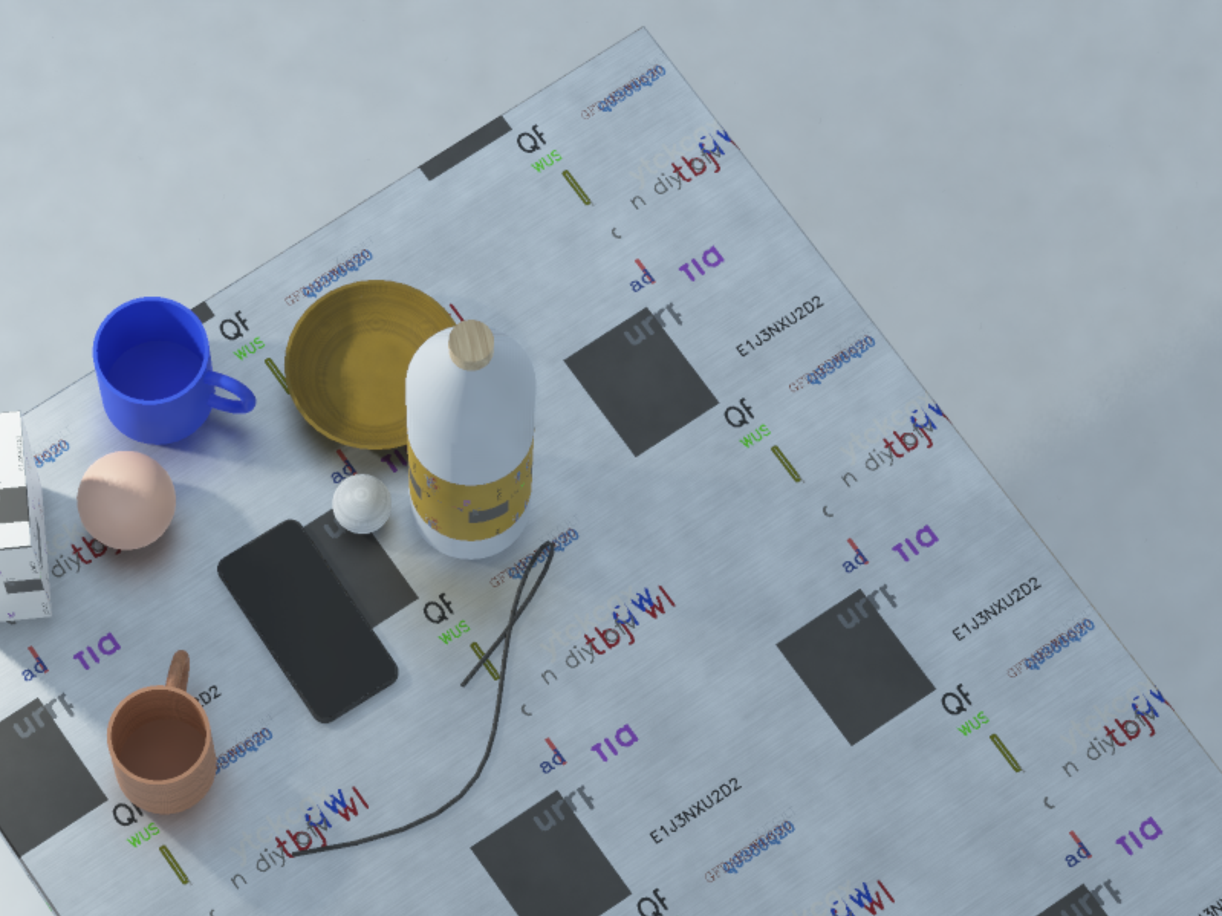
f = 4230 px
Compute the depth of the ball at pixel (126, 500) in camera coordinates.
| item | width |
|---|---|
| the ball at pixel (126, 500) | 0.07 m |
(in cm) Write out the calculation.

Physical span ≈ 7.0 cm (as stated)
Edge pixels: (91, 465), (160, 534)
Apparent span = √((160 − 91)² + (534 − 465)²) = 98 px
Distance from the camera = focal length × physical span ÷ apparent span = 4230 × 7.0 ÷ 98 = 302.1 cm
